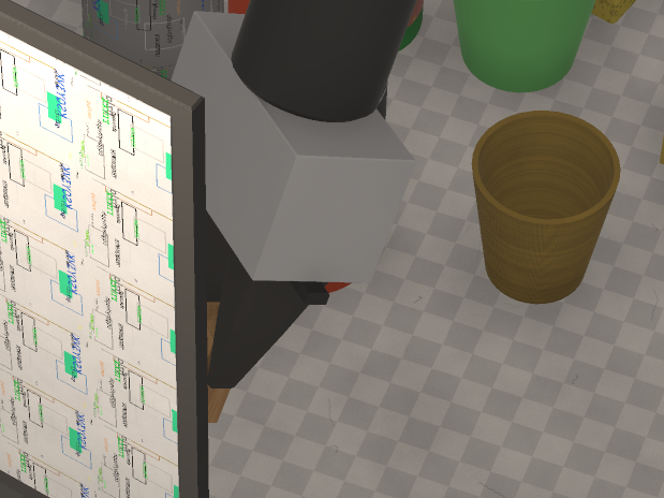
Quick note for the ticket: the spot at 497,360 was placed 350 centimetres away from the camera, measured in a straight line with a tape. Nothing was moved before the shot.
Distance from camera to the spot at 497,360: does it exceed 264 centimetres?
Yes.
